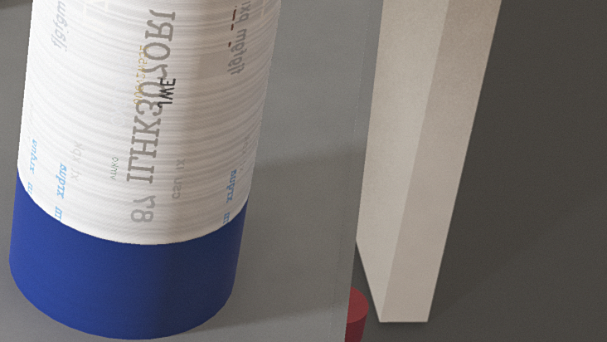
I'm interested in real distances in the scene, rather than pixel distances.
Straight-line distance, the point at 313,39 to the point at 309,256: 13.3 cm.
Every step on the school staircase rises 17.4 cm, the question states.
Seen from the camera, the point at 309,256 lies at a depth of 86.4 cm.
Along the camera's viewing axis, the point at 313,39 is 97 cm out.
